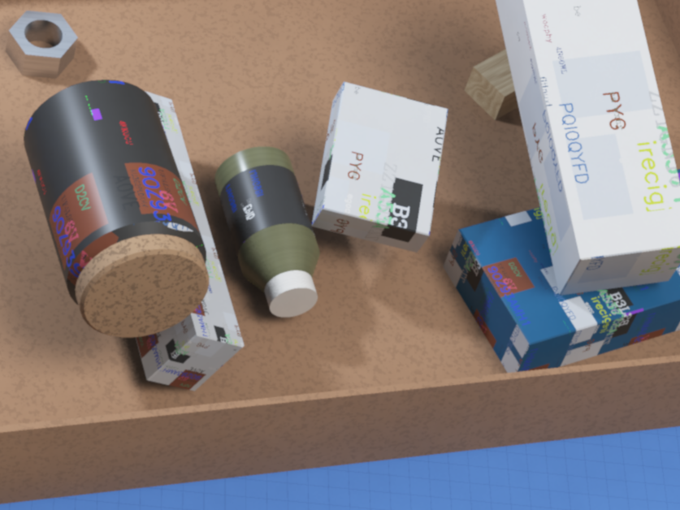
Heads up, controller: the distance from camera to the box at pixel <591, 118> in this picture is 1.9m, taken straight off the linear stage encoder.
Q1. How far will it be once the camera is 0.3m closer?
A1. 1.6m

